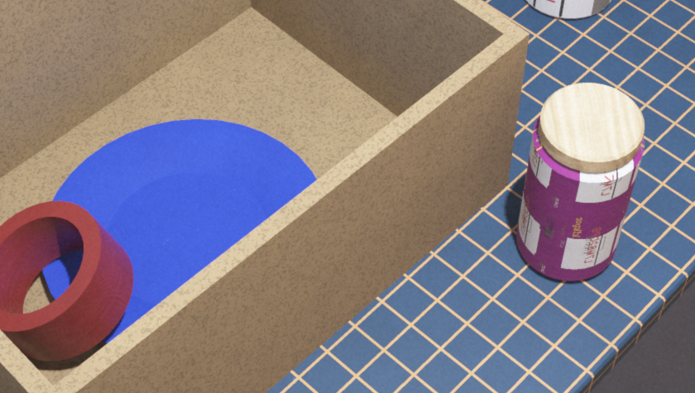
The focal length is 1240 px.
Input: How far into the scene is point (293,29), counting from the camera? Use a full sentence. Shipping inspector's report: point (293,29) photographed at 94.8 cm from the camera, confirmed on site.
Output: The distance from the camera to point (293,29) is 94.8 cm.
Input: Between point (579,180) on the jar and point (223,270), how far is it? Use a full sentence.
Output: Going straight from point (579,180) on the jar to point (223,270) covers 22.3 cm.
